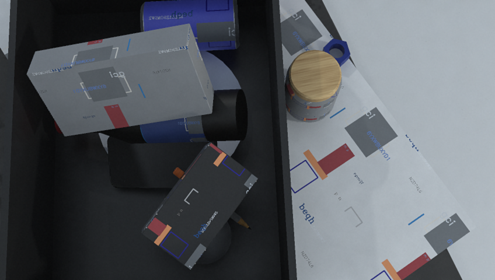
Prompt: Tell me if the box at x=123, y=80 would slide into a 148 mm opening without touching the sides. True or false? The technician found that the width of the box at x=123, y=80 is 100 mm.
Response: true

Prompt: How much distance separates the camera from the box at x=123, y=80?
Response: Depth: 701 mm.

